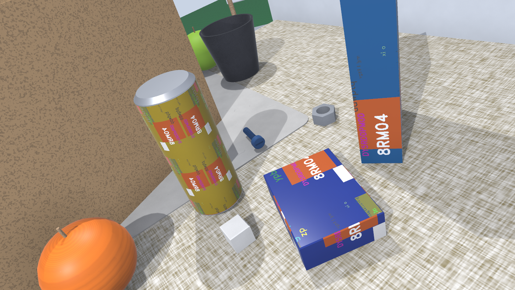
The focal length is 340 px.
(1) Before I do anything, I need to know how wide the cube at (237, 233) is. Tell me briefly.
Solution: Roughly 21 mm.
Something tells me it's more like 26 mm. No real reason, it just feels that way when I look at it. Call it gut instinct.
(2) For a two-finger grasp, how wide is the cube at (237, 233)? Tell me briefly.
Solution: Looks like 21 mm.
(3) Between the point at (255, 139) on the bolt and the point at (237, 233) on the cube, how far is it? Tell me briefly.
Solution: About 136 mm, straight-line.
